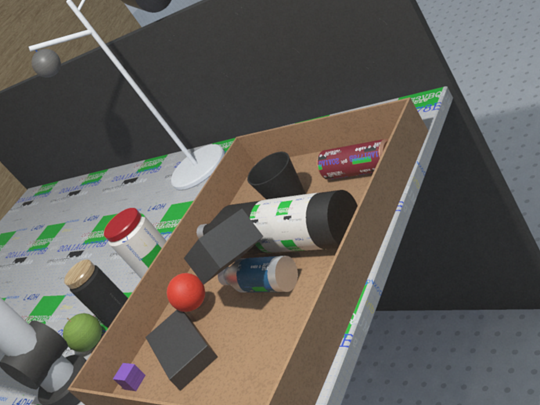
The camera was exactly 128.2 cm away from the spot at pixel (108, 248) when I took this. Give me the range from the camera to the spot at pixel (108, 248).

The spot at pixel (108, 248) sits 128.2 cm from the camera.

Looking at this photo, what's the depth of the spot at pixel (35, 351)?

The scene depth at the spot at pixel (35, 351) is 92.4 cm.

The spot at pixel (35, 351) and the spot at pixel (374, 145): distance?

The vector from the spot at pixel (35, 351) to the spot at pixel (374, 145) has a length of 55.3 cm.

